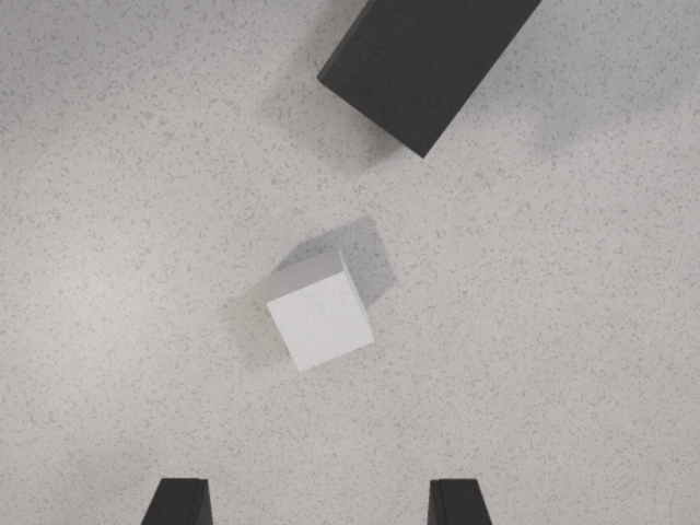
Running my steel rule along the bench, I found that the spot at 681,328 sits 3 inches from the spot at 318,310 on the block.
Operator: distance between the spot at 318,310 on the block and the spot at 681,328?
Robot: 3 inches
